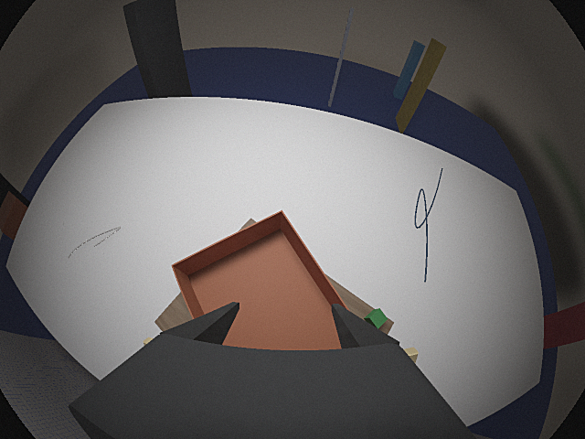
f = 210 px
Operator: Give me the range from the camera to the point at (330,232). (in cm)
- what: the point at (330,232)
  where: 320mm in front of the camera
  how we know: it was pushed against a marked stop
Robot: 32
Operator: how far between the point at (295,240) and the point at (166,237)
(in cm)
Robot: 20.4
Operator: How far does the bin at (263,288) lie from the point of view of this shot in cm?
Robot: 26.9
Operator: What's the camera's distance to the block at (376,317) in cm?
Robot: 24.3
